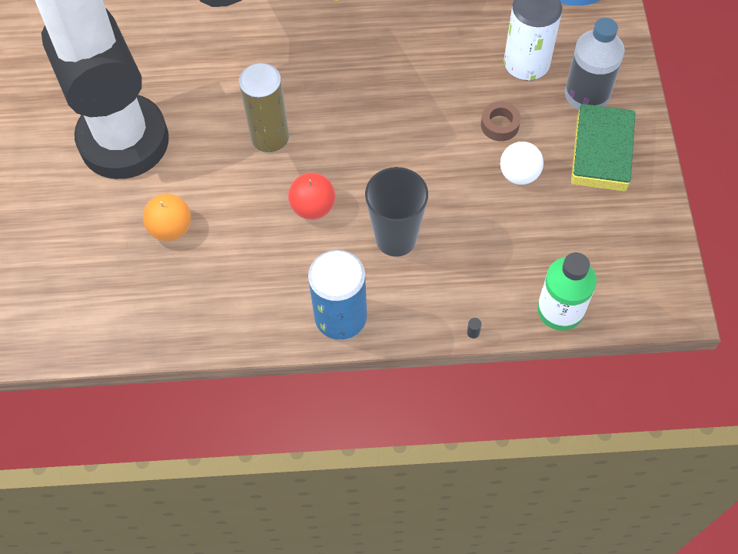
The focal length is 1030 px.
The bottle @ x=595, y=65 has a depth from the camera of 1.34 m.
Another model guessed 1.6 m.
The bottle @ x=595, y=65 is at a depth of 1.34 m.
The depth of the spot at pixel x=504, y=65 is 1.46 m.
